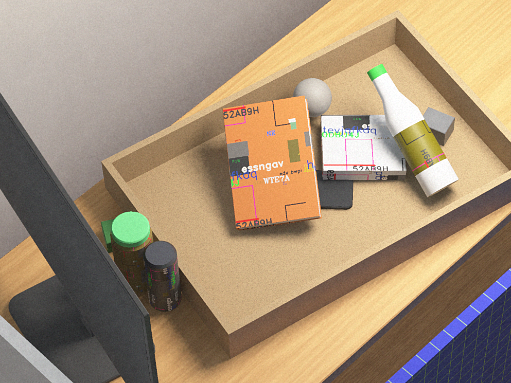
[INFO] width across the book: 14cm.
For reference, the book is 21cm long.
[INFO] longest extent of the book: 21cm.
